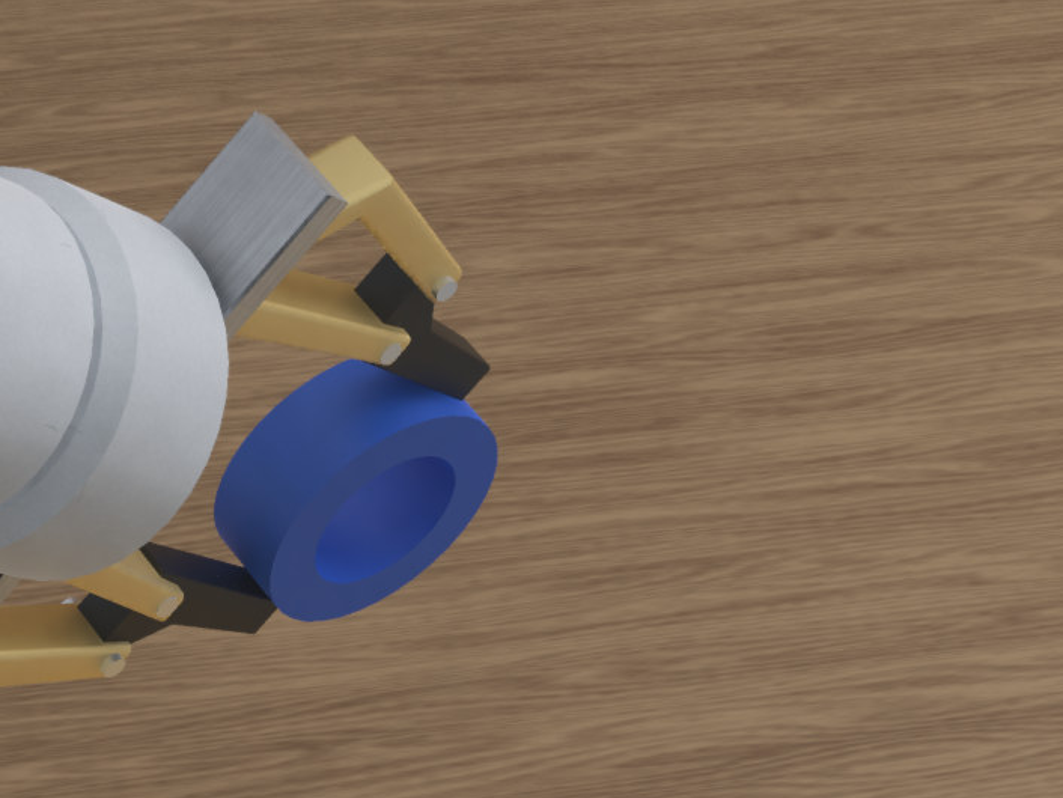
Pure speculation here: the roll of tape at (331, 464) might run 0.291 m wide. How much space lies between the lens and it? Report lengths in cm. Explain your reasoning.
Actual span ≈ 4.9 cm
Edge pixels: (248, 569), (458, 400)
Apparent span = √((458 - 248)² + (569 - 400)²) = 270 px
Focal length ≈ 3030 px
Depth = focal length × actual span / apparent span = 3030 × 4.9 / 270 = 55.0 cm
